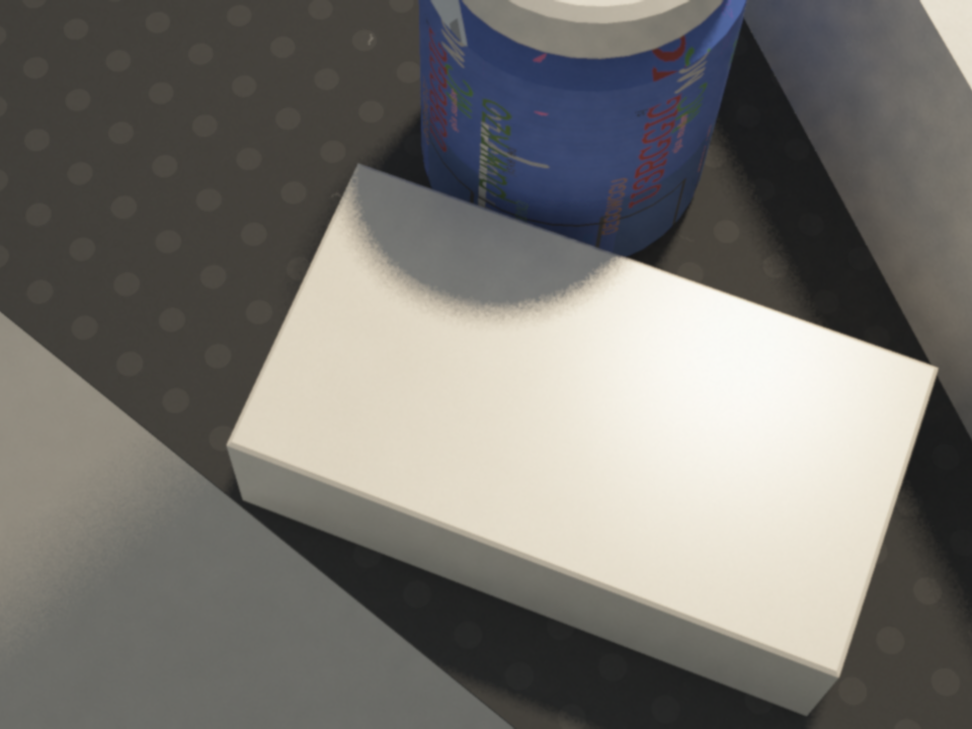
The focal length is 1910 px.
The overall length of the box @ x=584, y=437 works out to 5 inches.
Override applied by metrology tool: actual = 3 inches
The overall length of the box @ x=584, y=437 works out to 3 inches.
